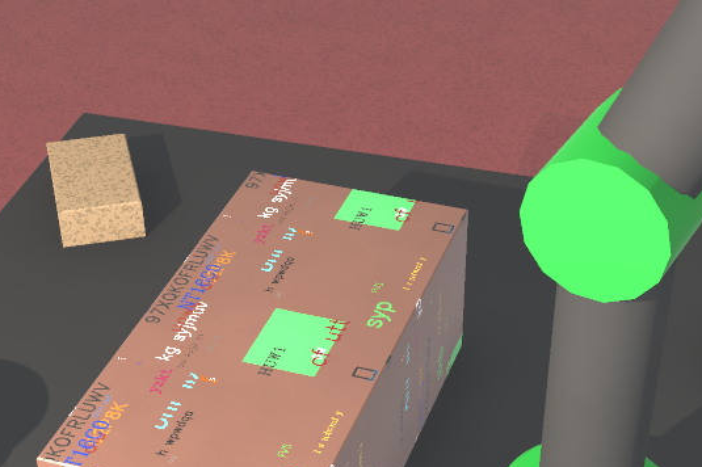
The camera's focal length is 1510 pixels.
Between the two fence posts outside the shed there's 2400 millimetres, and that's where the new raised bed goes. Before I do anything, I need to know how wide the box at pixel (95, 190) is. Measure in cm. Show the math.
Depth ≈ 87.6 cm
Edges: (55, 195), (136, 183)
Apparent size = √((136 − 55)² + (195 − 183)²) = 82 px
Physical size = depth × apparent size / focal length = 87.6 × 82 / 1510 = 4.8 cm
